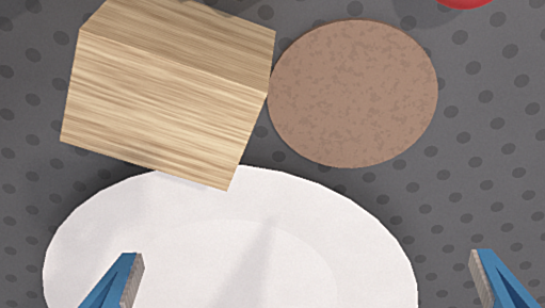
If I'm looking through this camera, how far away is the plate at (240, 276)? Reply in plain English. Maybe 38.2 centimeters.
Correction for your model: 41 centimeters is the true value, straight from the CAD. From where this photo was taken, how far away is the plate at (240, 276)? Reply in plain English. According to the information above, 41 centimeters.
